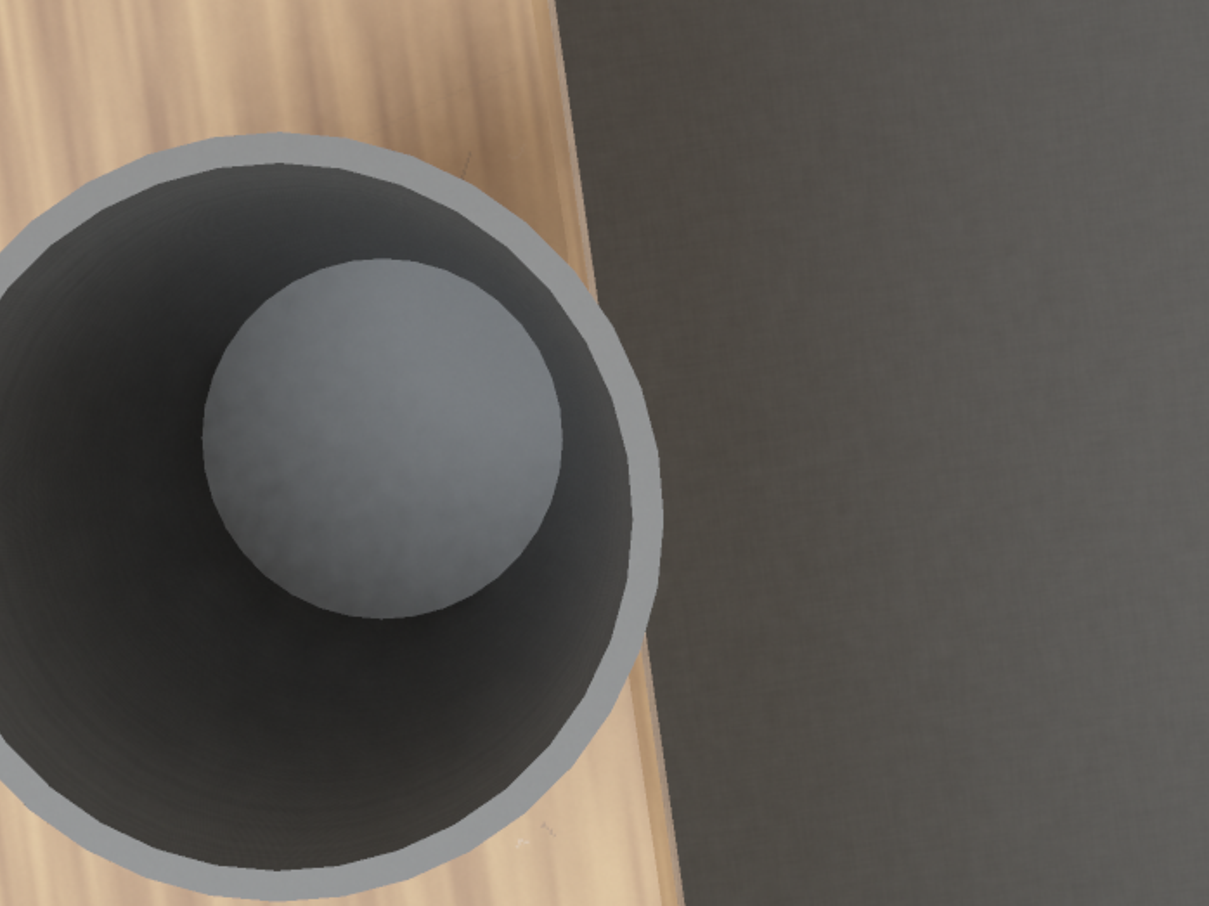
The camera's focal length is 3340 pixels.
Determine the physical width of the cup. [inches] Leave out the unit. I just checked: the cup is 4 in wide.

4

